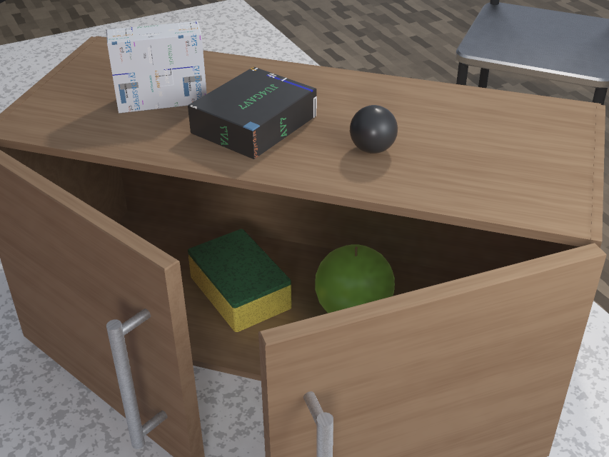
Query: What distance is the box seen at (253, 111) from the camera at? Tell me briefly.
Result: Roughly 68.5 cm.
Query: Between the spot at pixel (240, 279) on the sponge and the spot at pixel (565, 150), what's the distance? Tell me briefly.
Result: Around 34.6 cm.
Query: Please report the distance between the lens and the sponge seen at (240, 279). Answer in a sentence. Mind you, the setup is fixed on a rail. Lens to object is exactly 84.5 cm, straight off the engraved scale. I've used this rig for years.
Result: The camera is 84.5 cm from the sponge seen at (240, 279).
